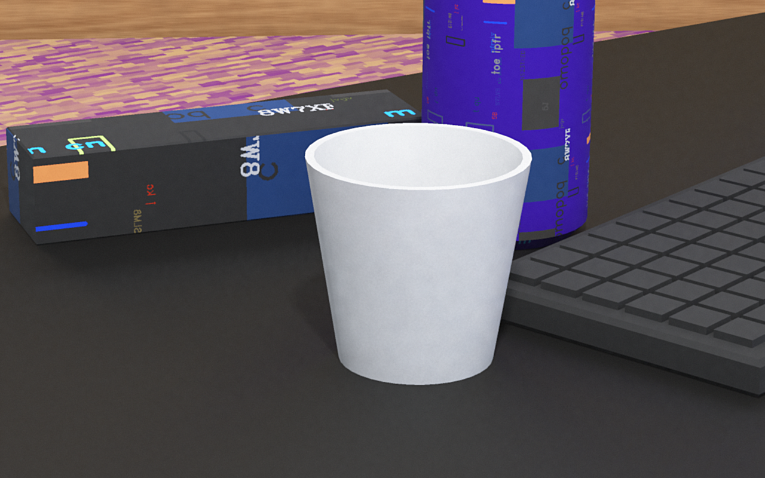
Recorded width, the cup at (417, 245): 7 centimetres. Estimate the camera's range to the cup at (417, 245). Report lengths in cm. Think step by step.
Physical size ≈ 7.0 cm (from the question)
Edge pixels: (321, 253), (513, 253)
Size in the image = 513 - 321 = 192 px
Focal length ≈ 2450 px
Distance from the camera = focal length × physical size / size in the image = 2450 × 7.0 / 192 = 89.3 cm
